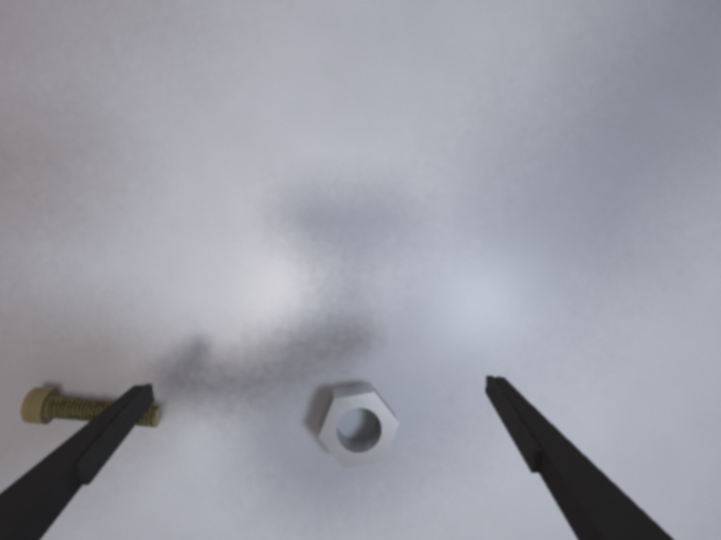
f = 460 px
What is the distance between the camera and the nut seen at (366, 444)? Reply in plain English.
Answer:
Seen from the camera, the nut seen at (366, 444) lies at a depth of 8.4 inches.
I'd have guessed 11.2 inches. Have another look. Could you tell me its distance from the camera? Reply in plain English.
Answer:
The camera depth at the nut seen at (366, 444) is 8.4 inches.
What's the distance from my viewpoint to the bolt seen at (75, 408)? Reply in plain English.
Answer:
The range from the camera to the bolt seen at (75, 408) is 7.9 inches.
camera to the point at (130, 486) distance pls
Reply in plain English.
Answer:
The camera depth at the point at (130, 486) is 8.4 inches.
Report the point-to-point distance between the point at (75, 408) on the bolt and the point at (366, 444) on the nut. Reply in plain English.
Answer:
The direct distance between the point at (75, 408) on the bolt and the point at (366, 444) on the nut works out to 5.1 inches.
